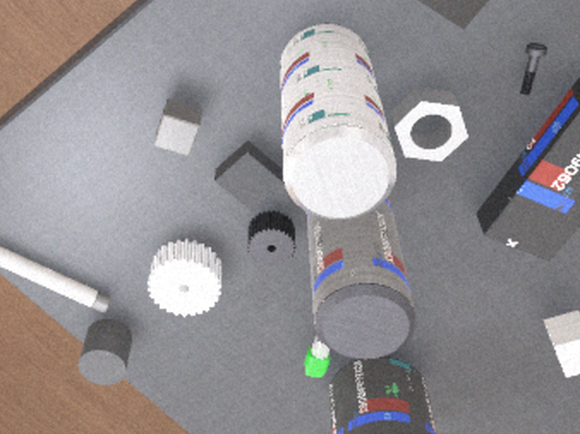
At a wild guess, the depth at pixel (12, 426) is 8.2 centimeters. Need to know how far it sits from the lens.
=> 185.7 centimeters
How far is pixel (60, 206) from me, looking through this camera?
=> 56 centimeters
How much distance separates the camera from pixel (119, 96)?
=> 51.3 centimeters
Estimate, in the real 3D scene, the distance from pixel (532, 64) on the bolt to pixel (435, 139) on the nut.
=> 7.1 centimeters
